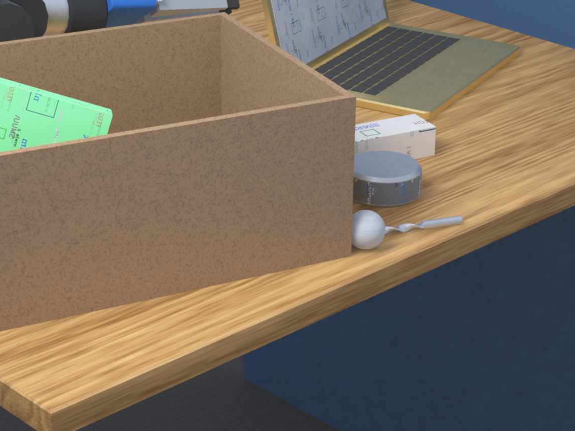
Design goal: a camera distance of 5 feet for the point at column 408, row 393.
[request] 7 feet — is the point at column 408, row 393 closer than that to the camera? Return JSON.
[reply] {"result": false}
